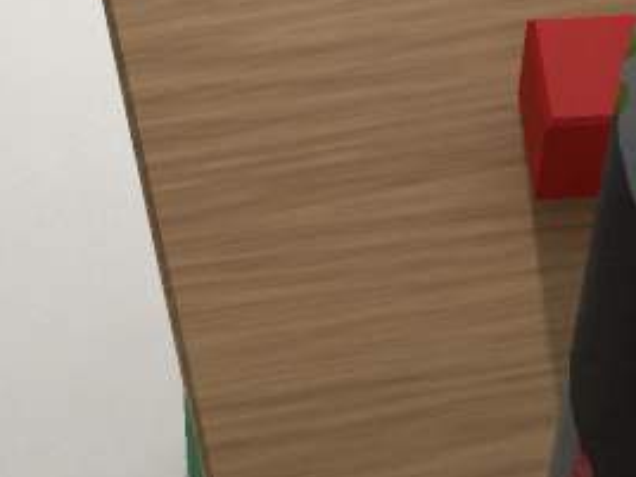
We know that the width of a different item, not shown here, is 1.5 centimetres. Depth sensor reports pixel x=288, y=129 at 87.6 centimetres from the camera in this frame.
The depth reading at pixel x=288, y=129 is 87.6 centimetres.
